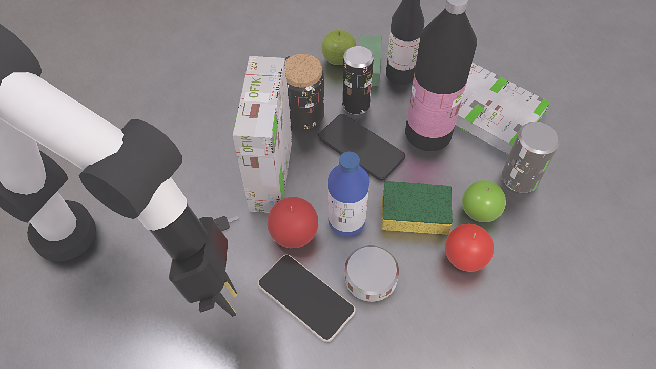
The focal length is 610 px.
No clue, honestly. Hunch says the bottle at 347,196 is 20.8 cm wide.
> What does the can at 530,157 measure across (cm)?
6.4 cm.
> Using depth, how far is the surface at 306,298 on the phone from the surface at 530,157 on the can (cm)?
42.3 cm.
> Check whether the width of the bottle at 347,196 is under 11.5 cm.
Yes.
